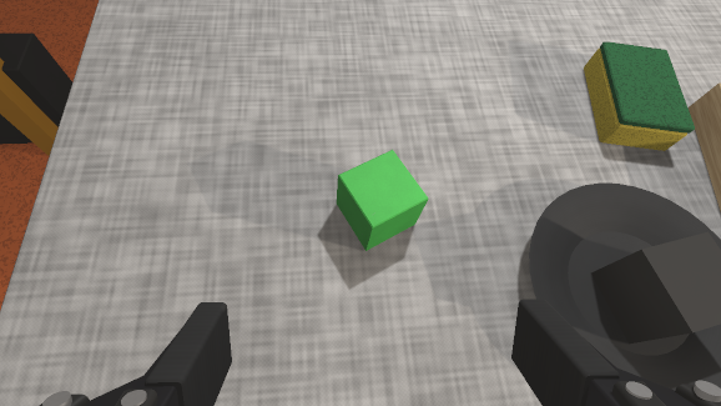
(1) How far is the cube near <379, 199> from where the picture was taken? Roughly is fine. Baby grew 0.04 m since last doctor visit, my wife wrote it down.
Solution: 0.24 m
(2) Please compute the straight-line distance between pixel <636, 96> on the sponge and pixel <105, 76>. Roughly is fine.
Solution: 0.43 m
